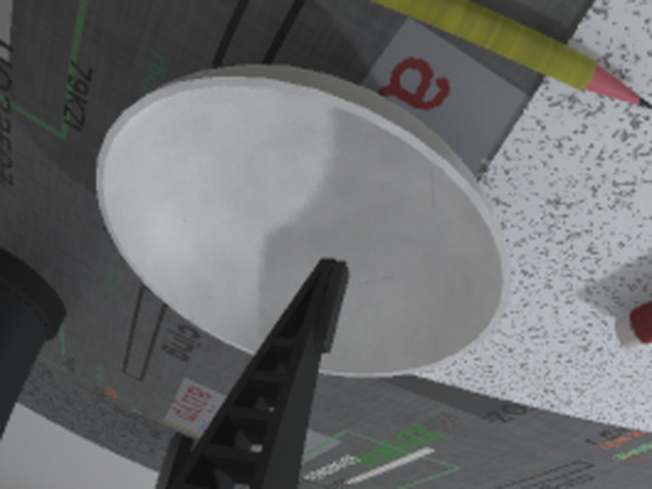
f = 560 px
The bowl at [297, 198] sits 9 inches from the camera.
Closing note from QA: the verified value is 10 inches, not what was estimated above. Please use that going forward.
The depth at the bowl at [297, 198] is 10 inches.
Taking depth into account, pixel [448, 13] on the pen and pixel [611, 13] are 2 inches apart.
